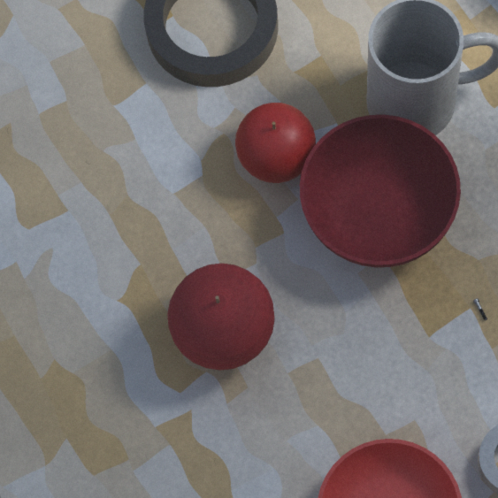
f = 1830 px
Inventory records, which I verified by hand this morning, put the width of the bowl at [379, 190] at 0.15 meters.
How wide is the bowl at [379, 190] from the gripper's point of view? 0.15 meters wide.
